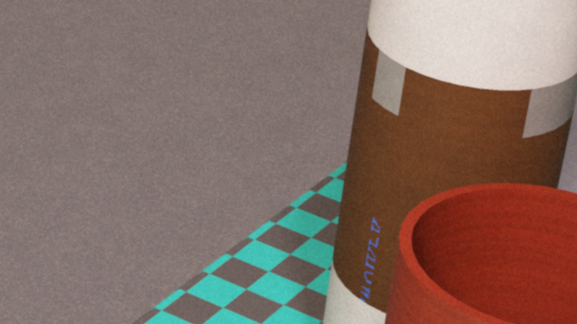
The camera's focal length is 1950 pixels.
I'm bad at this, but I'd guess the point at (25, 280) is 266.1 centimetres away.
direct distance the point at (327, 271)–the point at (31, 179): 189.6 centimetres
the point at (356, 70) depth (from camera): 289.9 centimetres
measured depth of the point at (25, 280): 229.6 centimetres
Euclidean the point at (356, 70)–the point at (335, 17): 18.7 centimetres
